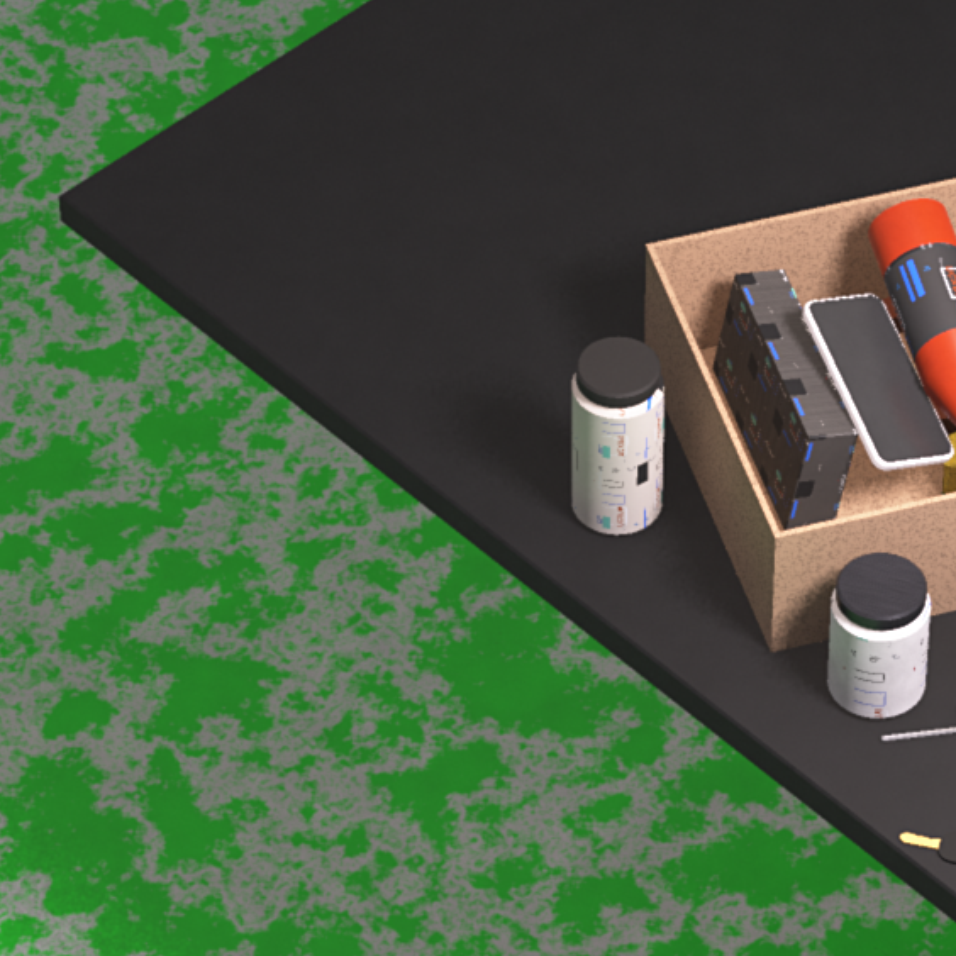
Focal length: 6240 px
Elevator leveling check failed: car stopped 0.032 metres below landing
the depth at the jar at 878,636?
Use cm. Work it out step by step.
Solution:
Physical size ≈ 11.7 cm
Edges: (875, 716), (883, 553)
Size in the image = √((883 − 875)² + (716 − 553)²) = 163 px
Distance = focal length × physical size ÷ size in the image = 6240 × 11.7 ÷ 163 = 447.9 cm
